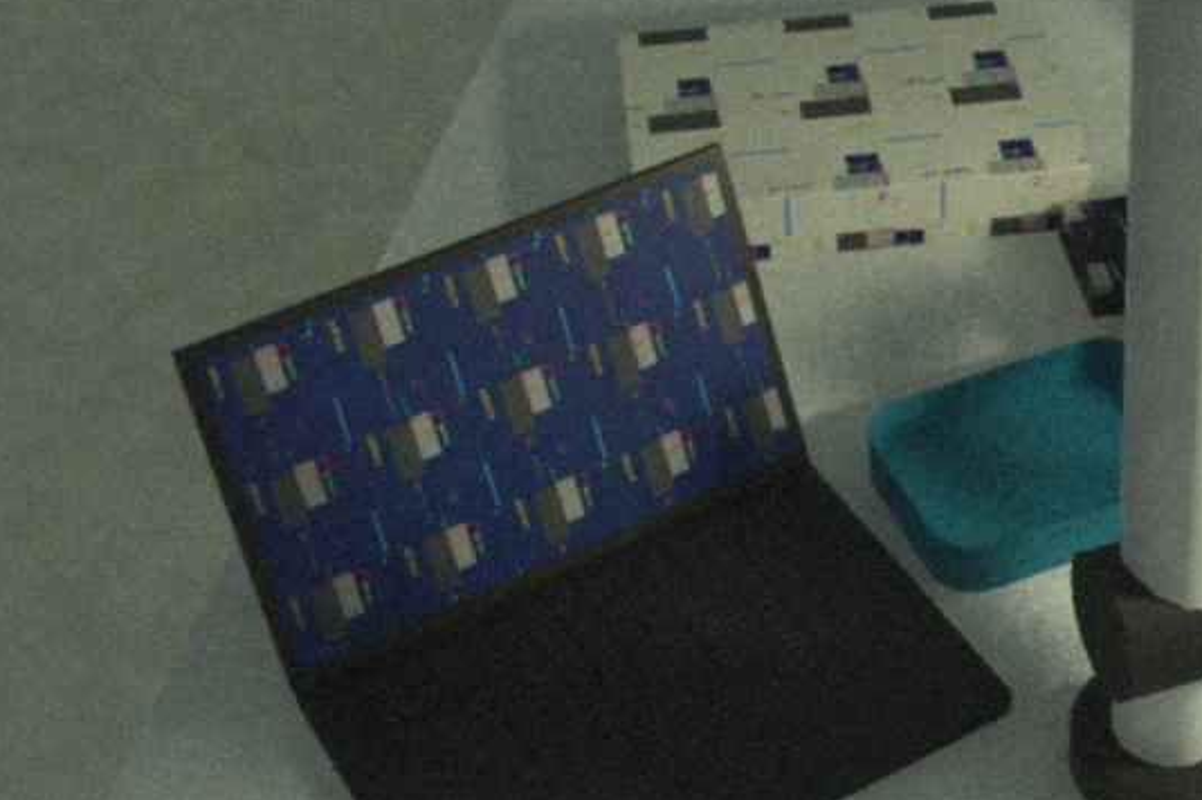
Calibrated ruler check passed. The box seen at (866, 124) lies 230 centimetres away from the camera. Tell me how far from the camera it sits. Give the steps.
Distance ≈ 230.0 cm, as given
There's nothing to calculate: the depth is 230.0 cm.
